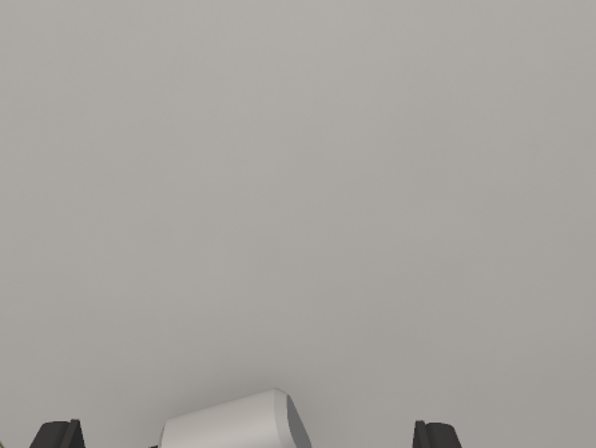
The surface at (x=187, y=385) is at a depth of 19.4 centimetres.
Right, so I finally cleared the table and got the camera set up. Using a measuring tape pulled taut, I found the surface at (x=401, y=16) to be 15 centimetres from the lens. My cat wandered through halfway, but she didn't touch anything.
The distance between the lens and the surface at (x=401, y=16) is 15 centimetres.
